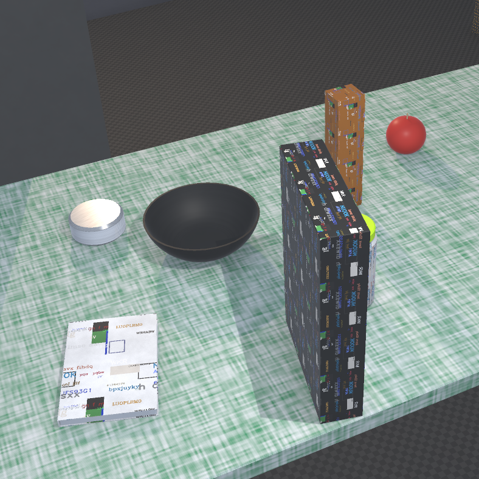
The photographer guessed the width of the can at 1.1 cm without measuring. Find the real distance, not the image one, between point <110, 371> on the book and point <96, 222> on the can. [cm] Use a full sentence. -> Going straight from point <110, 371> on the book to point <96, 222> on the can covers 30.1 cm.
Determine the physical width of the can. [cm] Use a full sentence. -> The width across the can works out to 8.2 cm.
